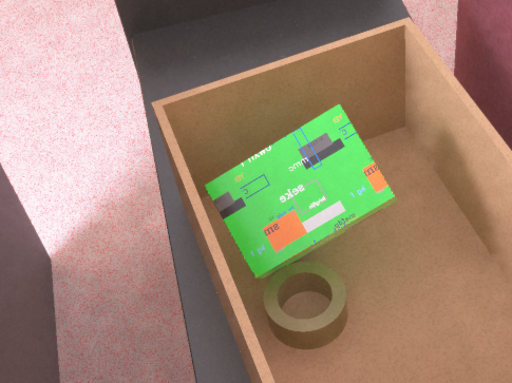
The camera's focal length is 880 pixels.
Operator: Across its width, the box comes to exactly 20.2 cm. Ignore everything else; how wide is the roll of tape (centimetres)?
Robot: 15
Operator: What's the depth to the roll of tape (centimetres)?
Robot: 168.1
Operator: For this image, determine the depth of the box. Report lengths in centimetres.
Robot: 159.1
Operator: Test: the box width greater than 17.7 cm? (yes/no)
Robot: Yes.
